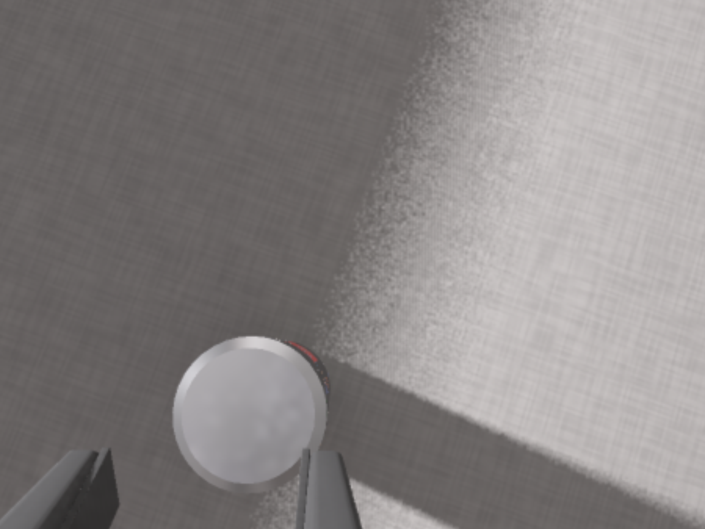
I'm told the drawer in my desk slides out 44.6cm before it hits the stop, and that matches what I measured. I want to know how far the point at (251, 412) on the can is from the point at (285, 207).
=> Approximately 16.8cm.
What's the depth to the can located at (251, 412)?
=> Its depth is about 21.6cm.
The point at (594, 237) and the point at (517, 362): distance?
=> Roughly 8.4cm in a straight line.
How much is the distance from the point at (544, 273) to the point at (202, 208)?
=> I'd say 19.6cm.
